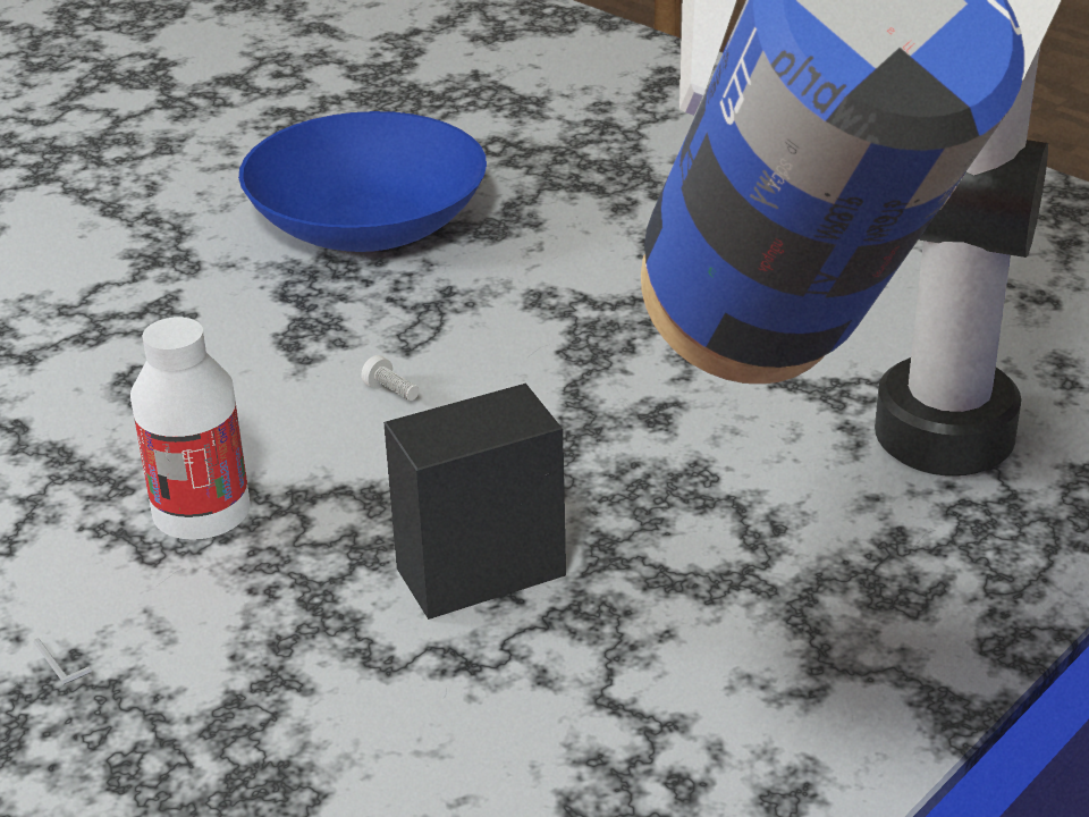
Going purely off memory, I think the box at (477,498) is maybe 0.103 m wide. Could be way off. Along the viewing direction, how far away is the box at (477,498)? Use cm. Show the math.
Real span ~ 8.9 cm
Opposite edges: (393, 524), (562, 477)
Apparent span = sqrt((562 - 393)**2 + (524 - 477)**2) = 175 px
Focal length ~ 1890 px
Depth = focal length * real span / apparent span = 1890 * 8.9 / 175 = 96.1 cm
